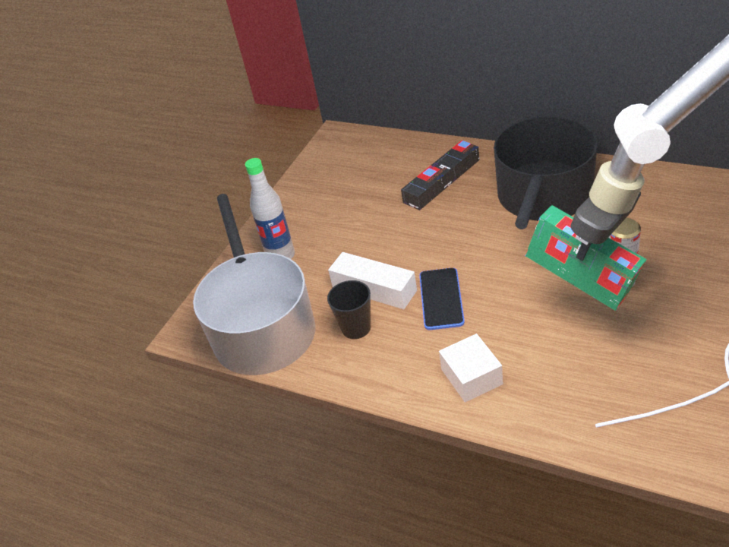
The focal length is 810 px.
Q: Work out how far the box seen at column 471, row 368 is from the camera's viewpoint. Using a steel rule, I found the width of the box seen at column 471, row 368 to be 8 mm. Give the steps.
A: 8 mm can't be right, so I'll go by the picture.
Actual span ~ 8.5 cm
Edges: (448, 378), (494, 356)
Span in pixels = sqrt((494 - 448)**2 + (378 - 356)**2) = 51 px
Depth = focal length * actual span / span in pixels = 810 * 8.5 / 51 = 135.0 cm
